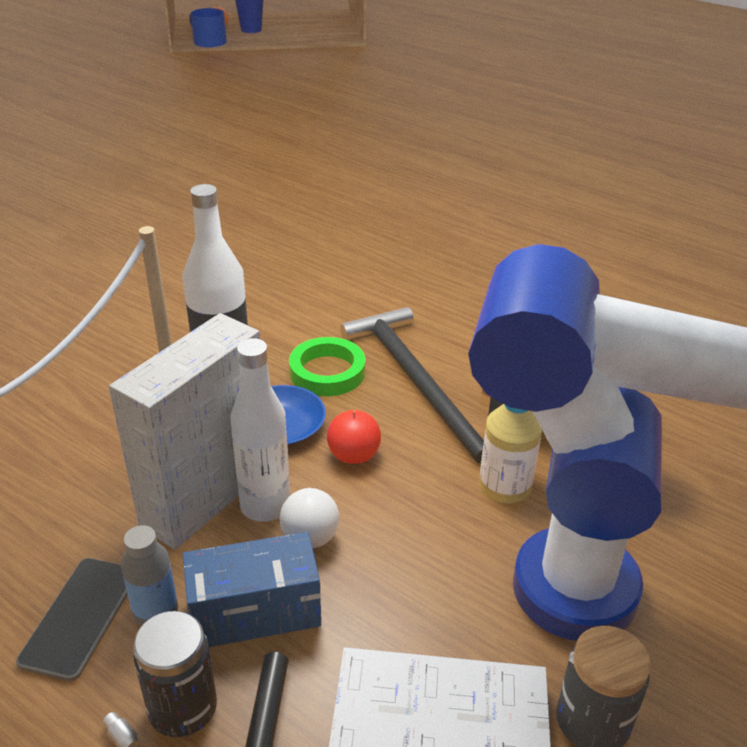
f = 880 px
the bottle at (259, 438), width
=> In reality, the bottle at (259, 438) is 5.7 centimetres wide.
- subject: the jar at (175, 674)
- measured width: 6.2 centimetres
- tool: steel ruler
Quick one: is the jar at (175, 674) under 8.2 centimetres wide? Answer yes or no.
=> Yes.
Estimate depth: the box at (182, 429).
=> The camera is separated from the box at (182, 429) by 92.5 centimetres.
